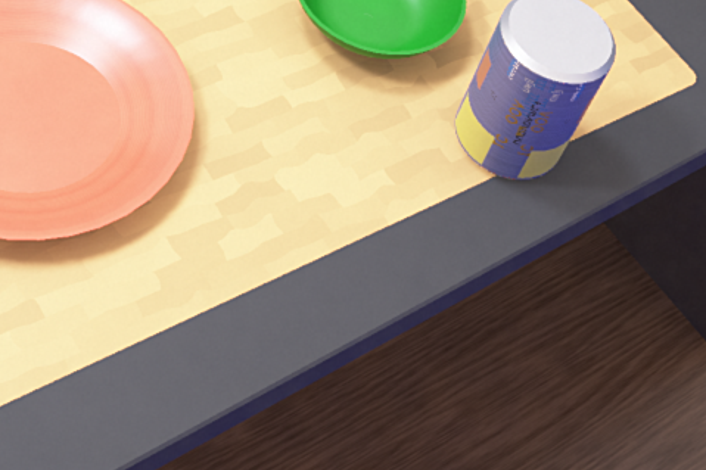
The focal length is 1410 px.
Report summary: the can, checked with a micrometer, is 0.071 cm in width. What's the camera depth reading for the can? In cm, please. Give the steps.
0.071 cm can't be right, so I'll go by the picture.
Physical size ≈ 7.1 cm
Edges: (480, 59), (584, 111)
Size in the image = √((584 - 480)² + (111 - 59)²) = 116 px
Distance = focal length × physical size / size in the image = 1410 × 7.1 / 116 = 86.3 cm
